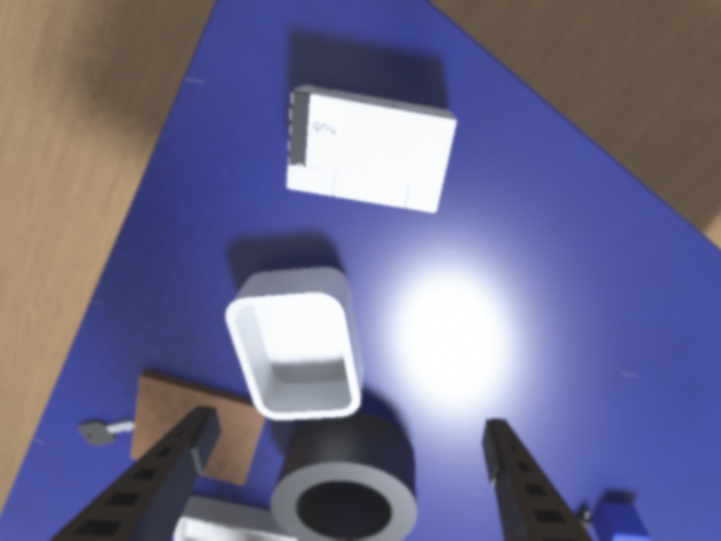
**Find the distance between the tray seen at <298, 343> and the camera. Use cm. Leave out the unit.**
31.1

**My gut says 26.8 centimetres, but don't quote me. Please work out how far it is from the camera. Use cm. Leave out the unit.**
31.1

